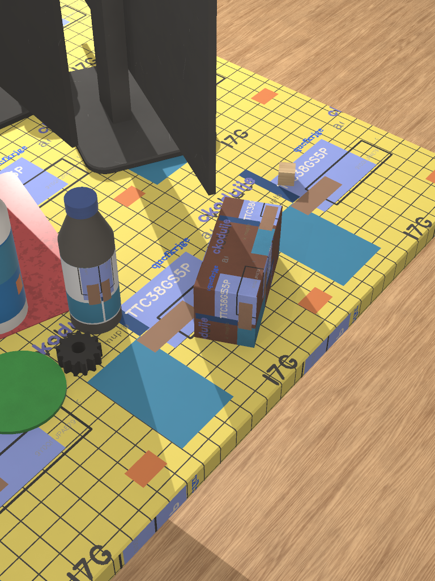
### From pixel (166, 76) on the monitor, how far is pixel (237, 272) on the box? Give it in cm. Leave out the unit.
24

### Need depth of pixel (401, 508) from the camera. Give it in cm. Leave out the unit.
156

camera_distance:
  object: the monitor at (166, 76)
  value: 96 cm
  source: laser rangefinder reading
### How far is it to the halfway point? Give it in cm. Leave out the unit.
48

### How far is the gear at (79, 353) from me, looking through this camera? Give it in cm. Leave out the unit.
87

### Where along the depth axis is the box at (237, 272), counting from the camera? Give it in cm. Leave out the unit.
87

